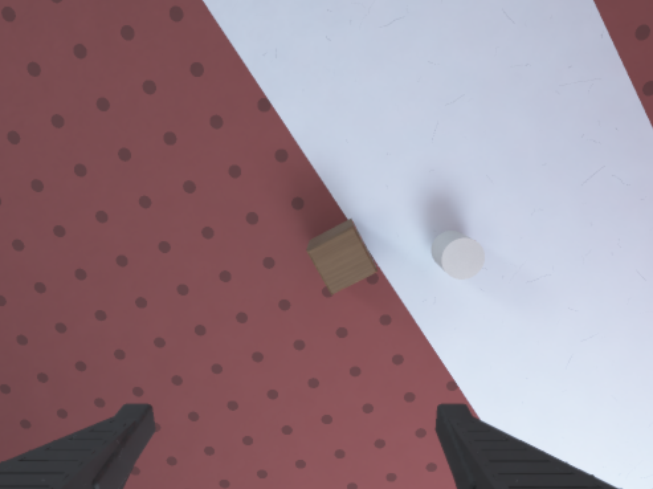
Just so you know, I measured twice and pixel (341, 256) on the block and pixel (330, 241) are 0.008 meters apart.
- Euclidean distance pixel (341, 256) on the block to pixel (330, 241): 0.008 meters
